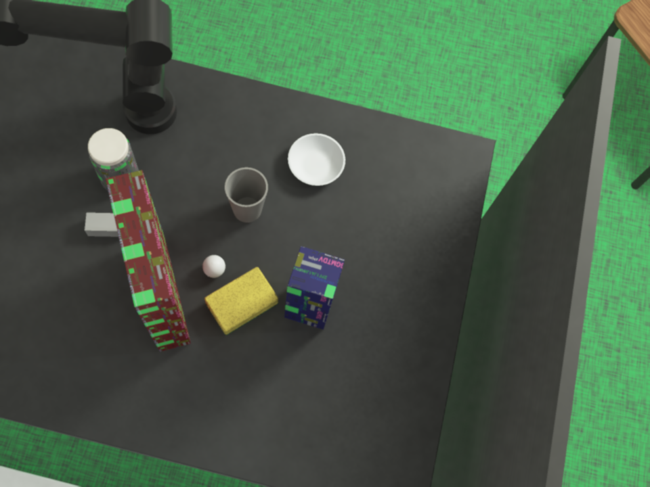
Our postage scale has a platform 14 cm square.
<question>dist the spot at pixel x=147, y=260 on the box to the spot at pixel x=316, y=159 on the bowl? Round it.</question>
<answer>Just about 50 cm.</answer>
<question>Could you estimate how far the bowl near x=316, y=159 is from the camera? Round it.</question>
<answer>154 cm, roughly.</answer>
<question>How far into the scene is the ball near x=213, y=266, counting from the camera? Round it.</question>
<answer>About 142 cm.</answer>
